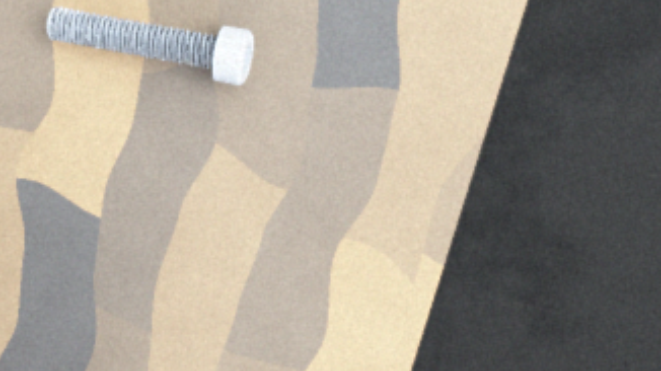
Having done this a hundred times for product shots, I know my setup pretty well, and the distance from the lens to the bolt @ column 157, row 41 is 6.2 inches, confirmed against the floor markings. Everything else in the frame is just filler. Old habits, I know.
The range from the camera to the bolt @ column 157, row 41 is 6.2 inches.
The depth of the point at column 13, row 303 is 7.1 inches.
